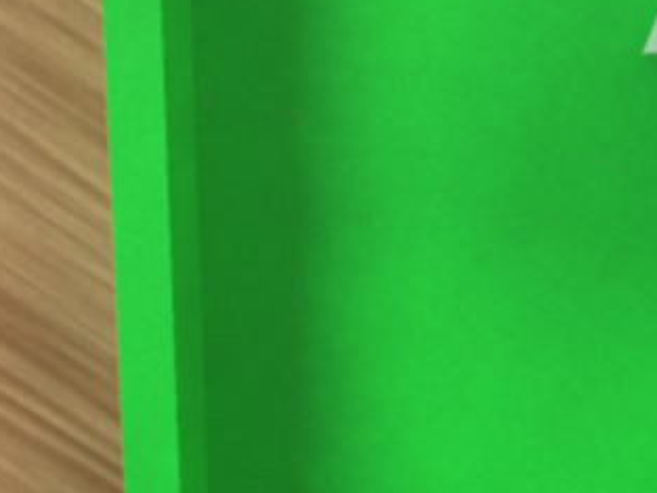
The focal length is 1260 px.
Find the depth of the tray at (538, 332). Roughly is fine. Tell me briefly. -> Roughly 0.15 metres from the viewpoint.
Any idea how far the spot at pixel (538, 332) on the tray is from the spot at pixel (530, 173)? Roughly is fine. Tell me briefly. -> Somewhere around 0.02 metres.
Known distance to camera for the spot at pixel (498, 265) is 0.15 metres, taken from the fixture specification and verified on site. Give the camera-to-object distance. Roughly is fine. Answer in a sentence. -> That's given as 0.15 metres.
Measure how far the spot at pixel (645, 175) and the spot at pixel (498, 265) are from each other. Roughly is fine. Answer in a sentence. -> It comes to 0.02 metres.
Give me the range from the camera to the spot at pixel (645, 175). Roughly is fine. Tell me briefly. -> Depth: 0.15 metres.
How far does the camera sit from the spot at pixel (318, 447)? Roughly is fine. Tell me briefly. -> 0.15 metres.
